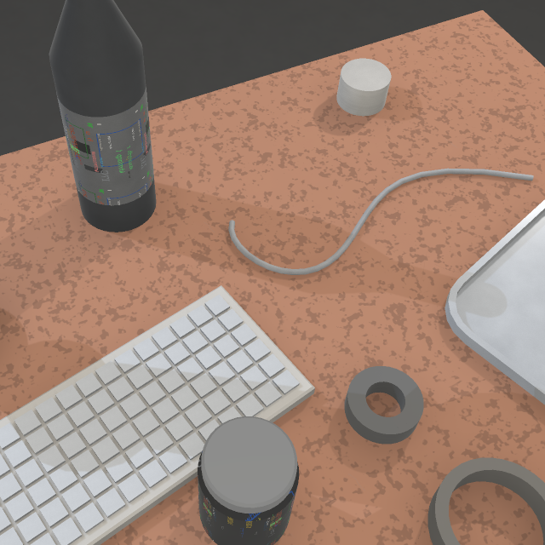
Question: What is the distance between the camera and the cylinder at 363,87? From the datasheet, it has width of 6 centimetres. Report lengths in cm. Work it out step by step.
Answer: True size = 6.0 cm (as stated)
Edge pixels: (339, 83), (387, 91)
Apparent size = sqrt((387 - 339)**2 + (91 - 83)**2) = 49 px
Focal length ~ 770 px
Depth = focal length * true size / apparent size = 770 * 6.0 / 49 = 94.3 cm
